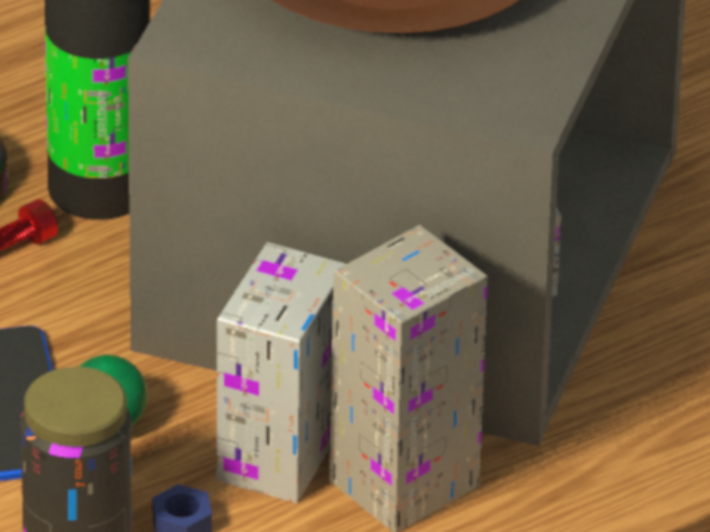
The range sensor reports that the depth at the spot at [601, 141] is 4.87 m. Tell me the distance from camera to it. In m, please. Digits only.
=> 4.87
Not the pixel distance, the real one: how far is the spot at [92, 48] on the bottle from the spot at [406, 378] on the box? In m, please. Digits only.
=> 0.4
